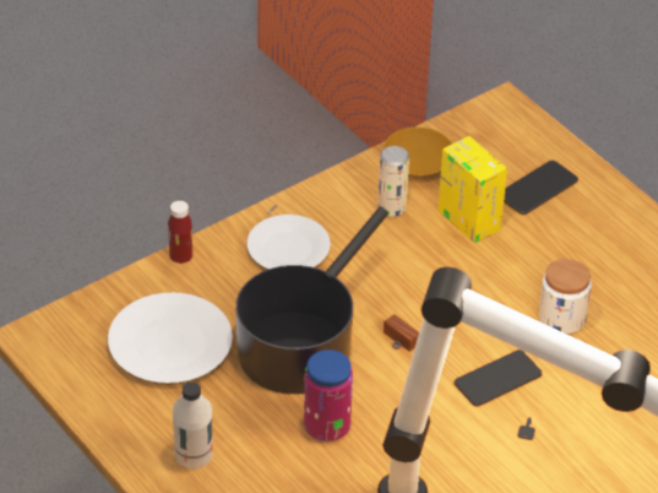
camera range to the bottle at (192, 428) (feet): 11.8
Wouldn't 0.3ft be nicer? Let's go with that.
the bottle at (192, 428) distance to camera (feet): 11.8
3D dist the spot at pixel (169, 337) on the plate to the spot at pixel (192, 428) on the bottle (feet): 1
